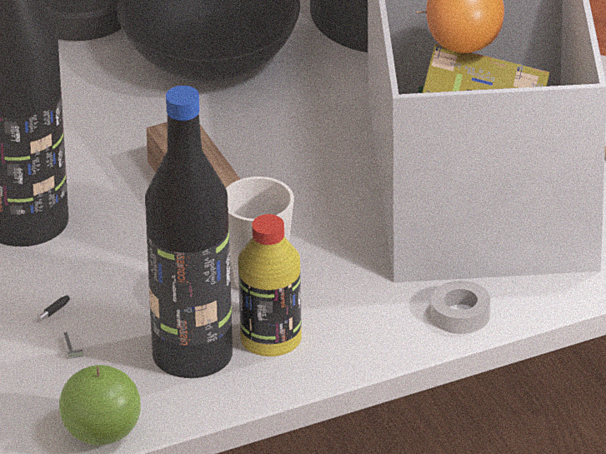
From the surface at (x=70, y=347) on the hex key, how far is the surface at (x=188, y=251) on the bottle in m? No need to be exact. Around 0.2 m.
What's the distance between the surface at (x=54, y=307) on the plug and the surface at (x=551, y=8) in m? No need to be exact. Around 0.6 m.
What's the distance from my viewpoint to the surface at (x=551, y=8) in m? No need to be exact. Around 4.6 m.
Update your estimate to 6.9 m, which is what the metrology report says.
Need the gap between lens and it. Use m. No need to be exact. 6.9 m.
